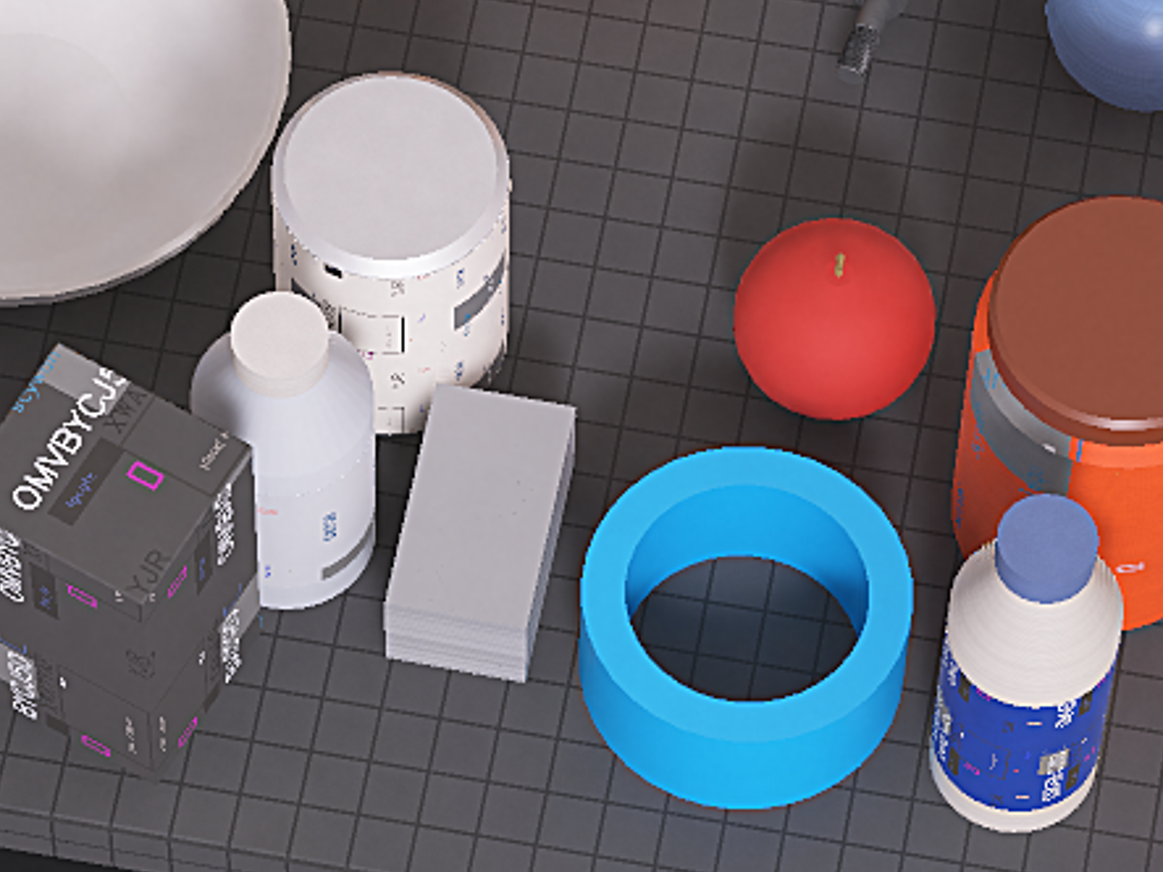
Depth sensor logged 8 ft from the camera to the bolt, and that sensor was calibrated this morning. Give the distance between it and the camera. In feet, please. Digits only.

8

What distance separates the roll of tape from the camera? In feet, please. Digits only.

7.7

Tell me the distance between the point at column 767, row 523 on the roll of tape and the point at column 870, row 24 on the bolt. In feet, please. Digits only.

0.6

